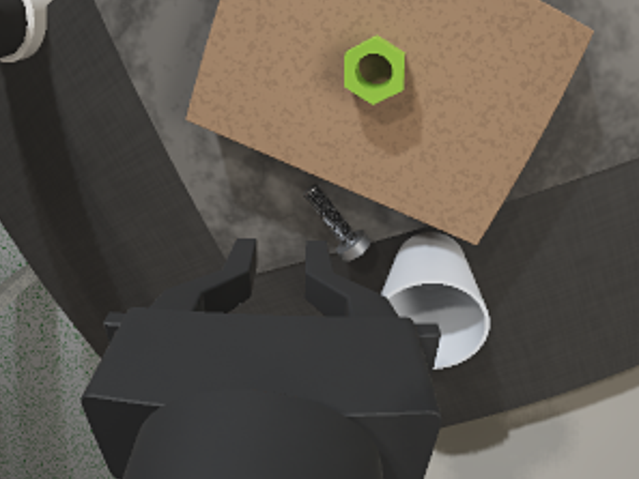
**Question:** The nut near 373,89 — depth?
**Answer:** 0.297 m

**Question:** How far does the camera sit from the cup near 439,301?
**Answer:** 0.423 m

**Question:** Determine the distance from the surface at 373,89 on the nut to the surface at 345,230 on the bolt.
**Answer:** 0.142 m

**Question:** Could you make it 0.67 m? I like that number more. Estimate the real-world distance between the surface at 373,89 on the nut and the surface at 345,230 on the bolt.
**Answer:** 0.142 m

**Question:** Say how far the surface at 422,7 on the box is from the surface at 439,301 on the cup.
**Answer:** 0.257 m

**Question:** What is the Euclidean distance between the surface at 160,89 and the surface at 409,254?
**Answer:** 0.262 m

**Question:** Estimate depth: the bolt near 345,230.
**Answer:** 0.405 m

